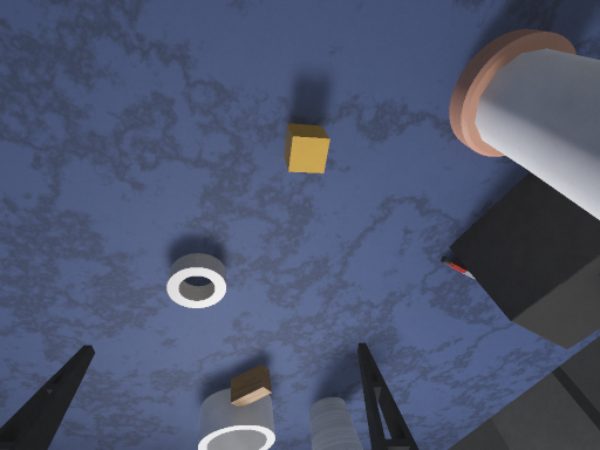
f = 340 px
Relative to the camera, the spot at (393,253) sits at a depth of 35 centimeters.
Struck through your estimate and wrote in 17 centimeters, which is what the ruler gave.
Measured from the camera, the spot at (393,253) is 17 centimeters away.
